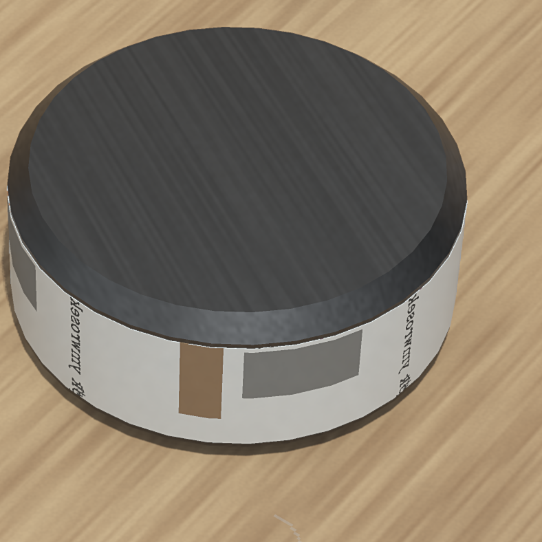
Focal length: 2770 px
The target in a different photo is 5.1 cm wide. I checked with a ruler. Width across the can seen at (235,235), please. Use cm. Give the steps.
Depth ~ 50.4 cm
Opposite edges: (8, 229), (461, 243)
Size in pixels = sqrt((461 - 8)**2 + (243 - 229)**2) = 453 px
Real size = depth * size in pixels / focal length = 50.4 * 453 / 2770 = 8.2 cm
